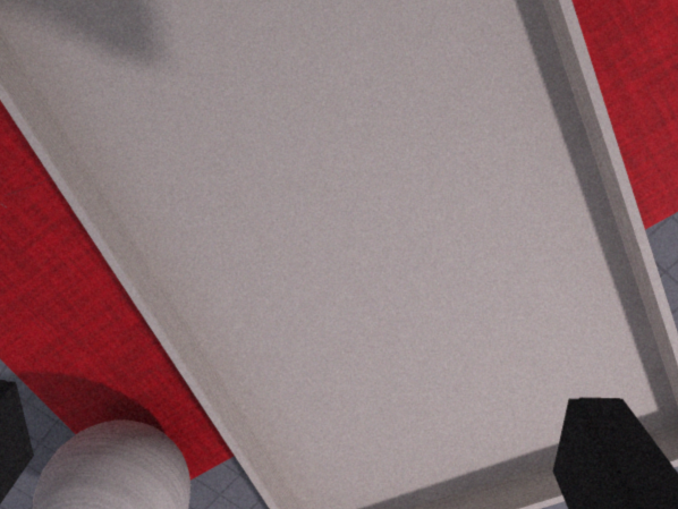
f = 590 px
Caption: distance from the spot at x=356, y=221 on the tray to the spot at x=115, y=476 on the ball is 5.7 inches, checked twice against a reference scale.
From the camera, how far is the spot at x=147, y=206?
Depth: 9.8 inches.
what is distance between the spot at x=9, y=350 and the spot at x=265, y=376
I get 4.9 inches.
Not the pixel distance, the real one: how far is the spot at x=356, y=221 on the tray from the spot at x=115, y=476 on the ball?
5.7 inches, as you mentioned.
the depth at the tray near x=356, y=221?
It's 9.7 inches away.
